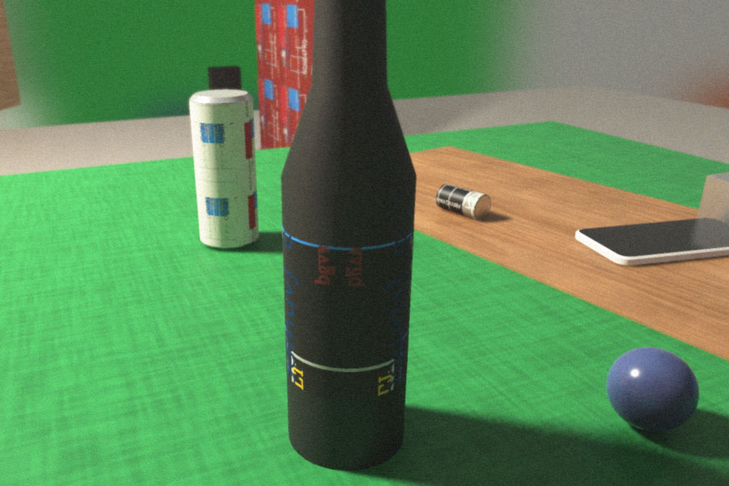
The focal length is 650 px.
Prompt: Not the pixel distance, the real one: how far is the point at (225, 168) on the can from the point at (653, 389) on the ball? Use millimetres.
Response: Approx. 358 mm

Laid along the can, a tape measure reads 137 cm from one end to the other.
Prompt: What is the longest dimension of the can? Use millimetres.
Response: 137 cm can't be right. It looks like about 137 mm.

